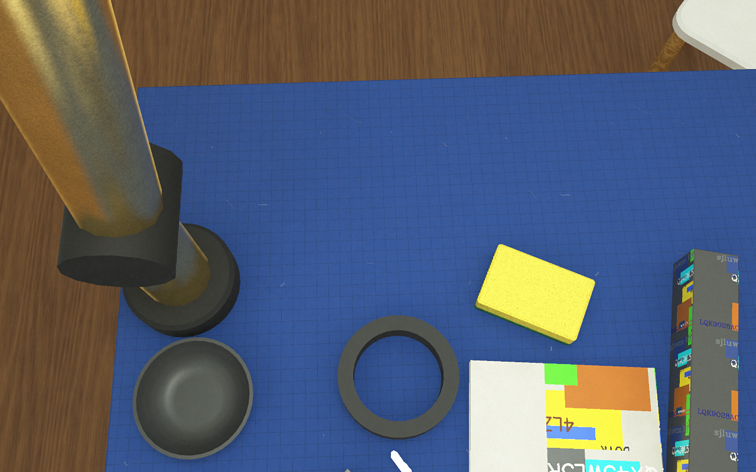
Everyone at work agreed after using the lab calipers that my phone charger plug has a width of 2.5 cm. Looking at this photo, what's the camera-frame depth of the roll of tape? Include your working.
Actual size ≈ 10.1 cm
Edges: (338, 377), (459, 377)
Apparent size = 459 - 338 = 121 px
Focal length ≈ 720 px
Distance from the camera = focal length · actual size / apparent size = 720 · 10.1 / 121 = 60.1 cm
